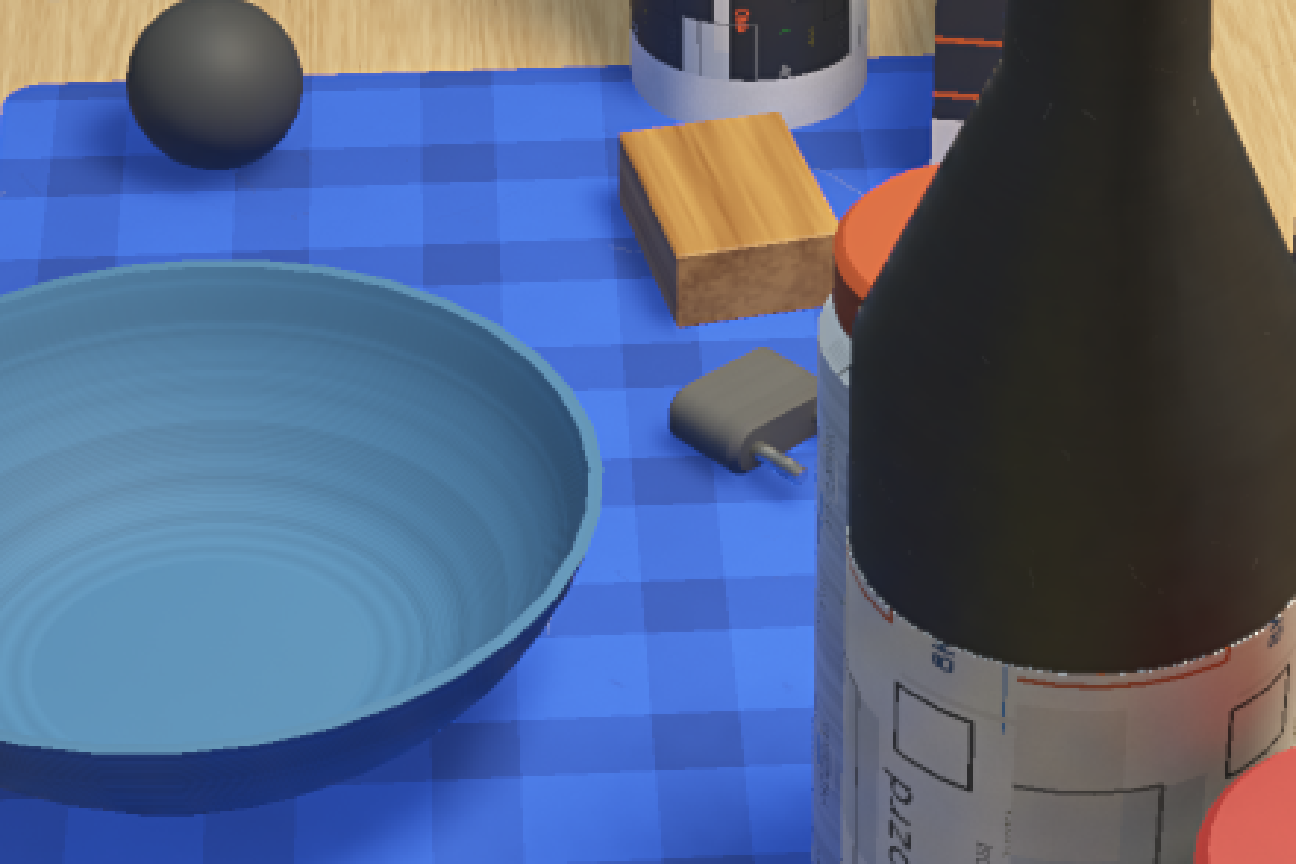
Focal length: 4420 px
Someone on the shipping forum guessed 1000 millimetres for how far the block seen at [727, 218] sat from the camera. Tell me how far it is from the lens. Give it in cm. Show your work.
Real size: about 4.5 cm
Opposite edges: (637, 232), (826, 204)
Size in the image = sqrt((826 - 637)^2 + (232 - 204)^2) = 191 px
Distance = focal length * real size / size in the image = 4420 * 4.5 / 191 = 104.1 cm
